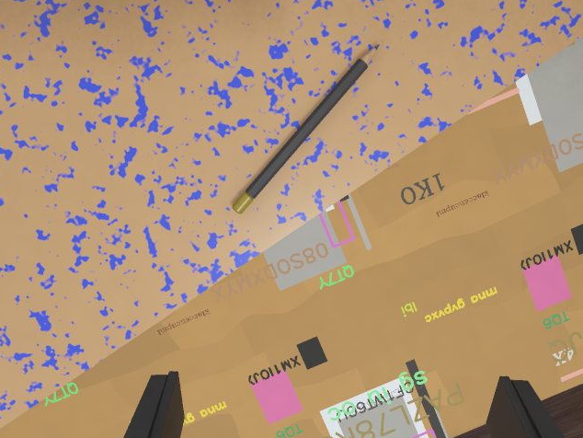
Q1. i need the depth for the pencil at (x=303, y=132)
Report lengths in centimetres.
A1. The camera is 33.3 centimetres from the pencil at (x=303, y=132).

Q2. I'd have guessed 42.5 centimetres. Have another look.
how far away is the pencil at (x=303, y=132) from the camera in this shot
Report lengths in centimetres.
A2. Roughly 33.3 centimetres from the viewpoint.

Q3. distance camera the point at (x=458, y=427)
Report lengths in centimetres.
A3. Somewhere near 38.1 centimetres.

